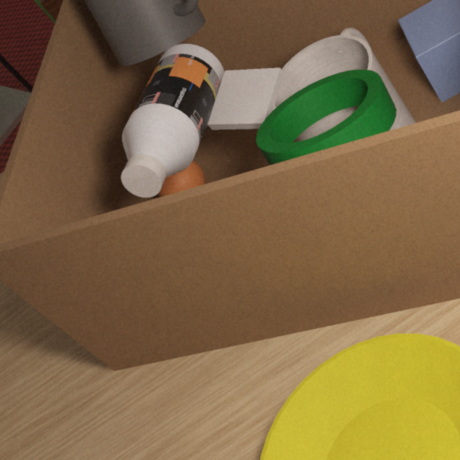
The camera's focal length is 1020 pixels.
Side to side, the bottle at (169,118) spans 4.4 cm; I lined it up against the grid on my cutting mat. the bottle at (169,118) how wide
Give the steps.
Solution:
Actual span ≈ 4.4 cm (your figure)
No estimate is needed, so the answer is 4.4 cm.
